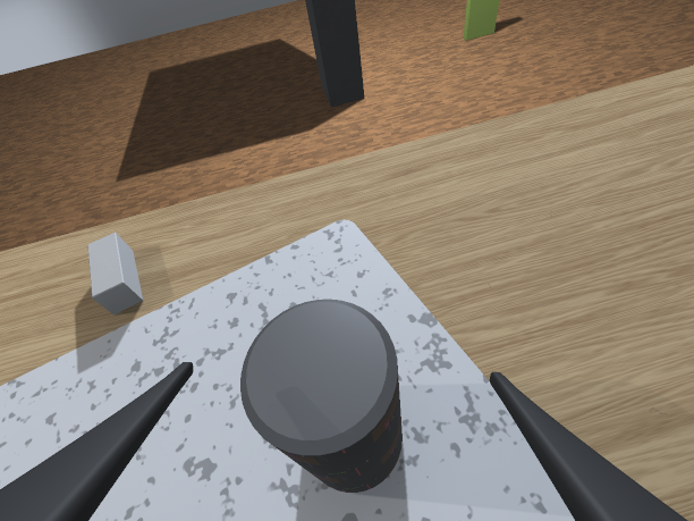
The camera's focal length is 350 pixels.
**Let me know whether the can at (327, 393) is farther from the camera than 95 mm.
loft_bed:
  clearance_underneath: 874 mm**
Yes.

